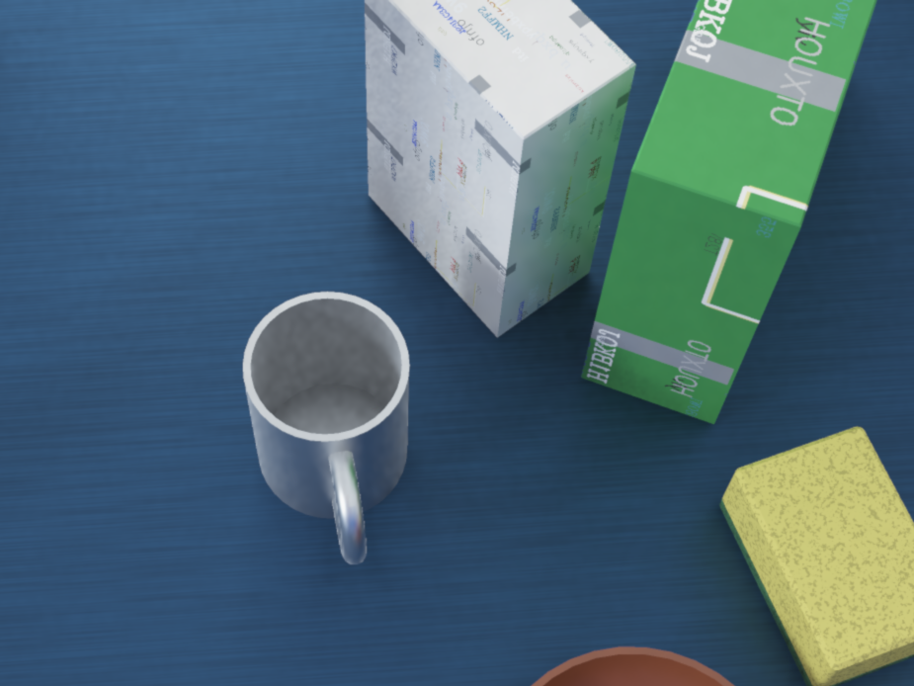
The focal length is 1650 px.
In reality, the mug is 6cm wide.
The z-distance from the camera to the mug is 75cm.
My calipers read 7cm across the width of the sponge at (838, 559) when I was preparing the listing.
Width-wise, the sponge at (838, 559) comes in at 7cm.
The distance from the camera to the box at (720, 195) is 60cm.
